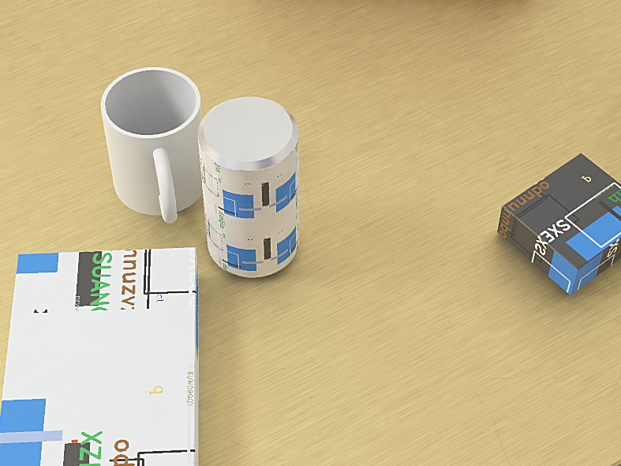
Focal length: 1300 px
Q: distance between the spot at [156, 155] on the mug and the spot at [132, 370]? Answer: 15.6 centimetres
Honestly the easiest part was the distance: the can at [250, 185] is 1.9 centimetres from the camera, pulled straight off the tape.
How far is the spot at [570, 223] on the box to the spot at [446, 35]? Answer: 23.8 centimetres
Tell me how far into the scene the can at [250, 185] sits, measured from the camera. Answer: 1.9 centimetres can't be right. It looks like about 83.8 centimetres.
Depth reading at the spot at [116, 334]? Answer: 84.9 centimetres
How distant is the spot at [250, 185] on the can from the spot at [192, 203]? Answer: 13.4 centimetres
